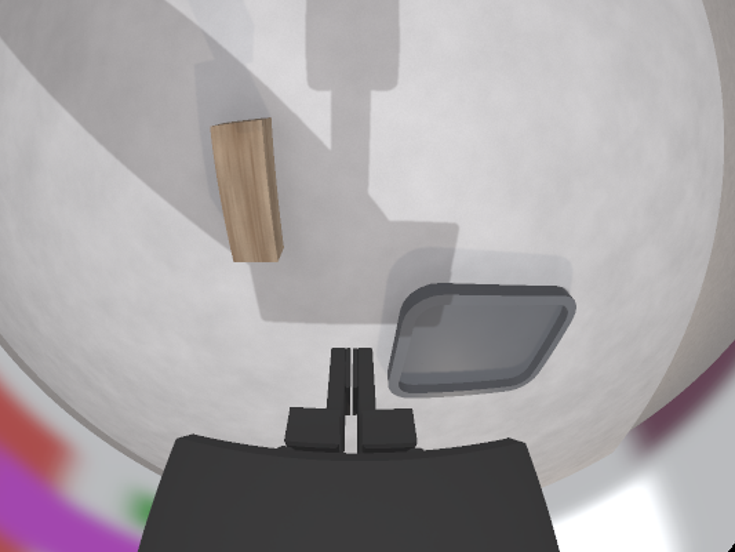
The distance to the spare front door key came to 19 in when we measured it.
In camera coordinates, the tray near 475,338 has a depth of 8 in.
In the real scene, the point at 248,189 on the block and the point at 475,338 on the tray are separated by 7 in, point to point.
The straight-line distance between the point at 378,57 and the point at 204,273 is 6 in.
